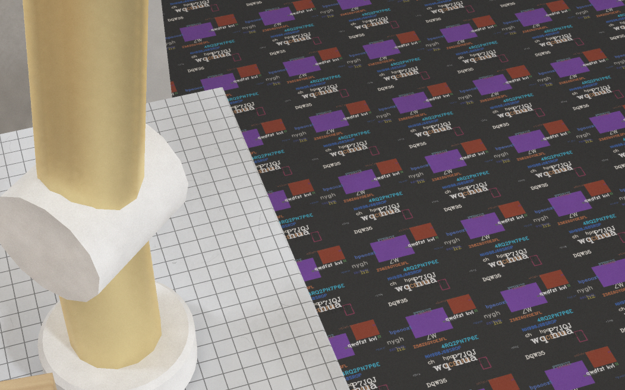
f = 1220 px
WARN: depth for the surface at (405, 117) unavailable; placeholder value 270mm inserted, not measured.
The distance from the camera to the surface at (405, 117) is 2132mm.
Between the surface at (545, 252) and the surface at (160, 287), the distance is 1130mm.
